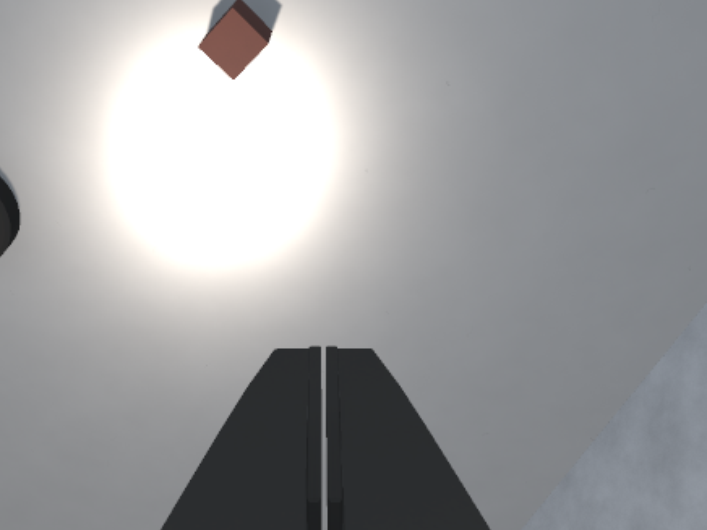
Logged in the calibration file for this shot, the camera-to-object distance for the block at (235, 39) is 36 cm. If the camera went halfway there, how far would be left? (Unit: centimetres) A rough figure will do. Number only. 18
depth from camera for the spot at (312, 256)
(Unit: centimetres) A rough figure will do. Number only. 48
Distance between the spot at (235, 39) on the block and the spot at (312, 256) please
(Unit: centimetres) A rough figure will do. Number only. 18
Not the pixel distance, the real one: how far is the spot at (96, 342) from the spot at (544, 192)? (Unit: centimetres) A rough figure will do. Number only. 38
